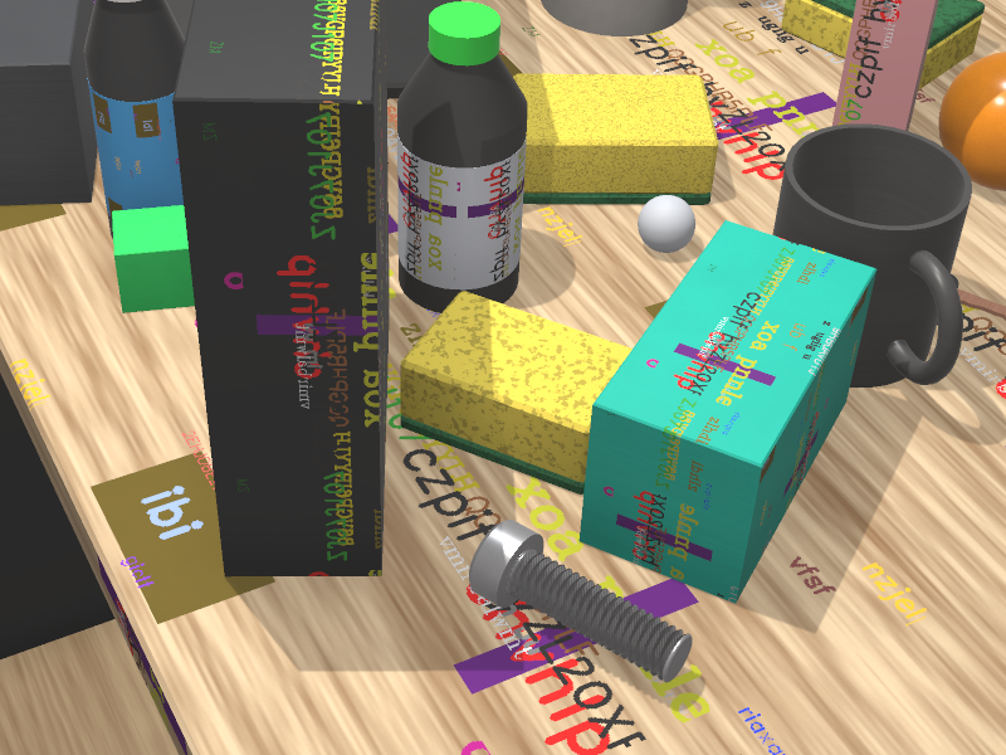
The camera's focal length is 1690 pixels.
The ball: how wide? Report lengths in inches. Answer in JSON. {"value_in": 1}
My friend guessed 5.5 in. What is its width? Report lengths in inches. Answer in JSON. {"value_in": 1}
